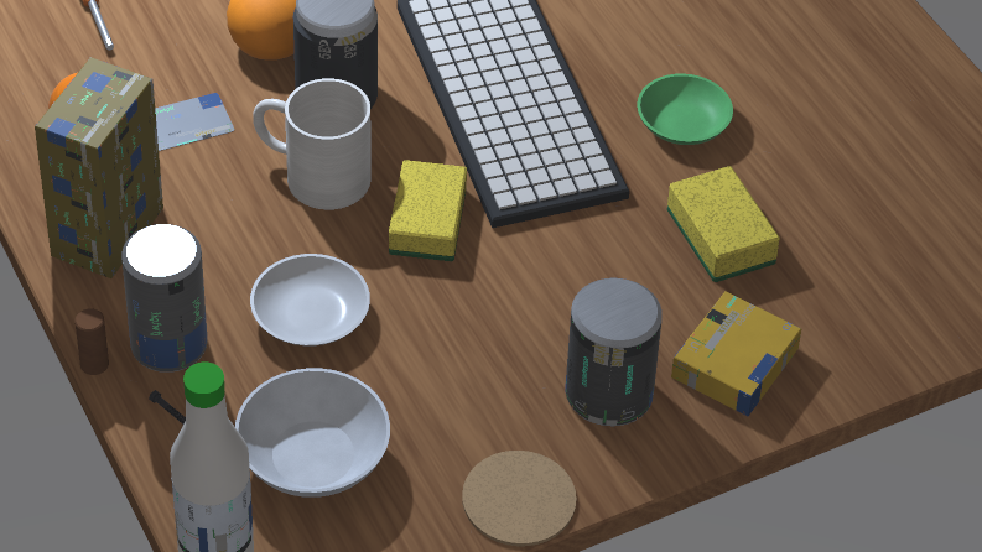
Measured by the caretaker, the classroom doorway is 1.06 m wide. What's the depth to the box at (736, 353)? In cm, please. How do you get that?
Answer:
Actual size ≈ 7.8 cm
Edges: (695, 332), (778, 374)
Apparent size = √((778 - 695)² + (374 - 332)²) = 93 px
Focal length ≈ 2640 px
Depth = focal length · actual size / apparent size = 2640 · 7.8 / 93 = 221.4 cm
